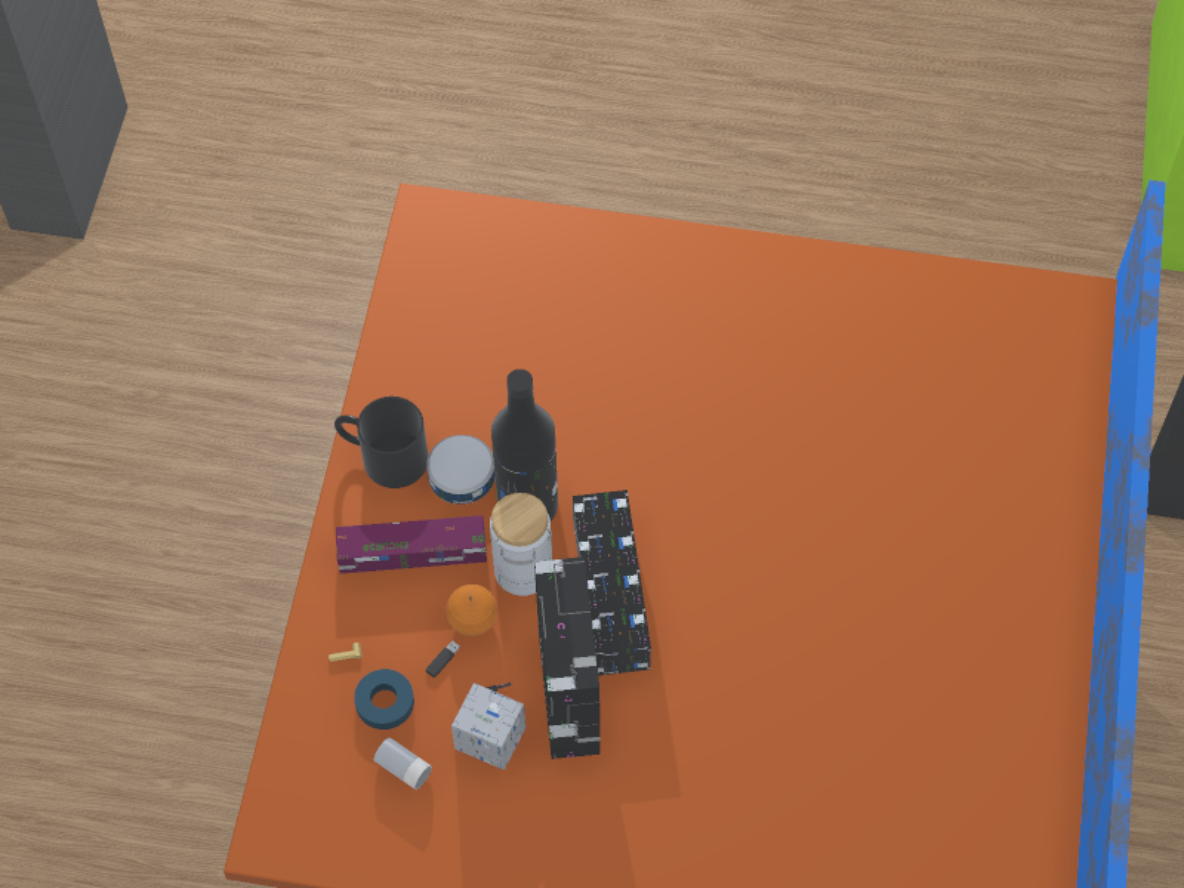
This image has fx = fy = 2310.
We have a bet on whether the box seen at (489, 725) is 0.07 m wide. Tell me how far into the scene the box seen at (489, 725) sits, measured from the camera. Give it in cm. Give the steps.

True span ≈ 7.8 cm
Edge pixels: (458, 711), (518, 740)
Span in the image = √((518 - 458)² + (740 - 711)²) = 67 px
Depth = focal length × true span / span in the image = 2310 × 7.8 / 67 = 268.9 cm
